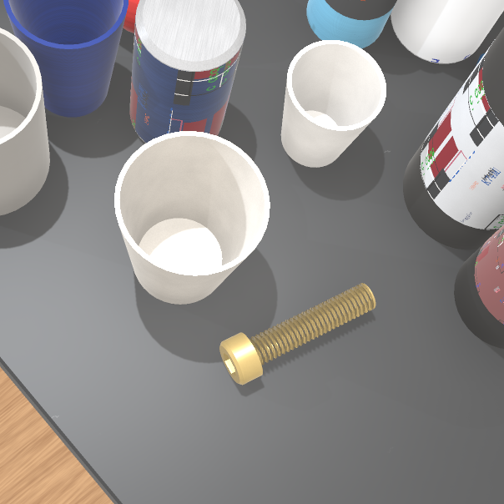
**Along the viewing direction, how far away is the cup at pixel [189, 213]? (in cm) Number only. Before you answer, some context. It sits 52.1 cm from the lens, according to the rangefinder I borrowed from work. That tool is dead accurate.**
52.1

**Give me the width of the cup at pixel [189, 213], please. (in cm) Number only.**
7.4

